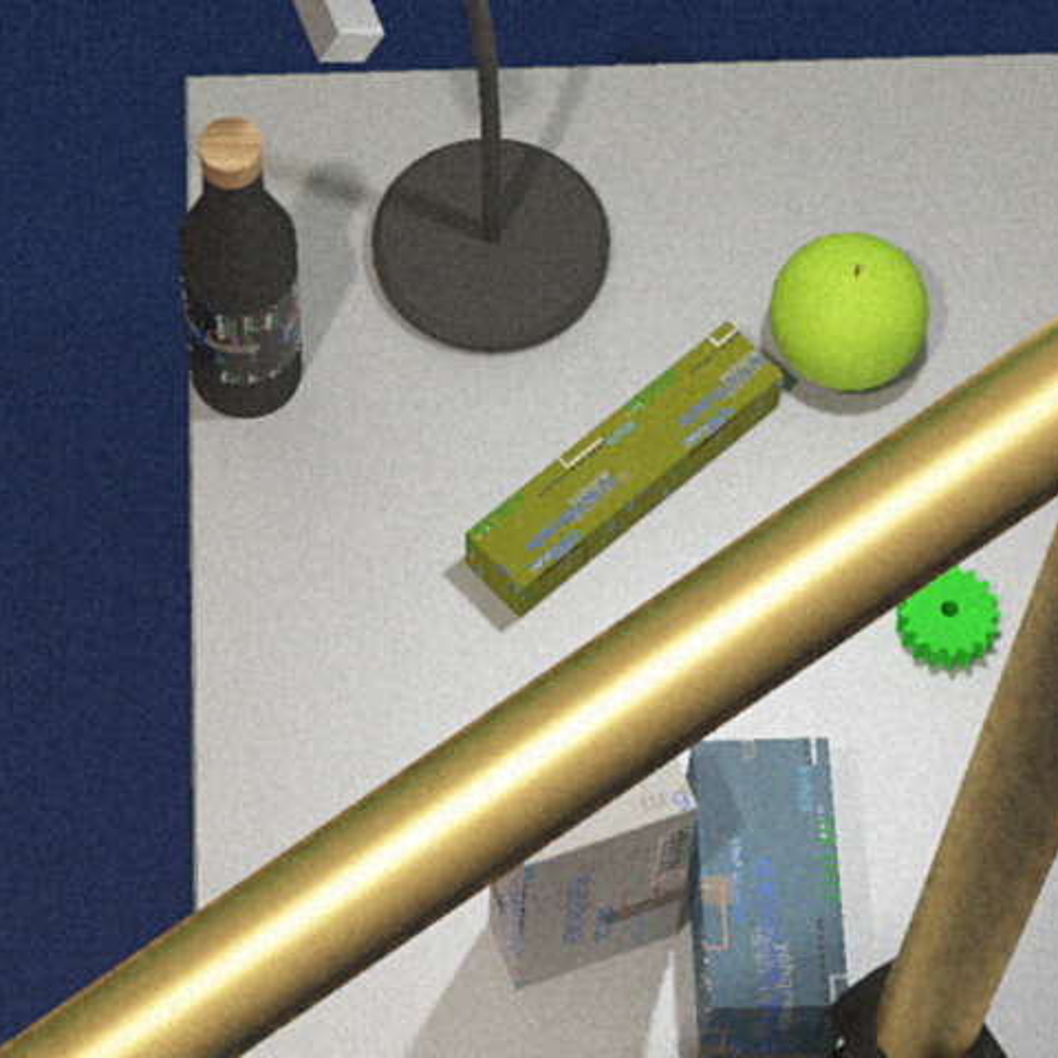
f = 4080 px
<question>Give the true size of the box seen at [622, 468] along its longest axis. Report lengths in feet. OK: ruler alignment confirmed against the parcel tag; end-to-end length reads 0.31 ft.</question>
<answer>0.6 ft.</answer>
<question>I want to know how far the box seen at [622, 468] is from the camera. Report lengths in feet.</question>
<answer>6.9 ft.</answer>
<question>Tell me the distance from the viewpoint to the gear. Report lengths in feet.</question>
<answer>6.8 ft.</answer>
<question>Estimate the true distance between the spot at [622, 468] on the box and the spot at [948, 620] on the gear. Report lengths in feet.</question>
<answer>0.6 ft.</answer>
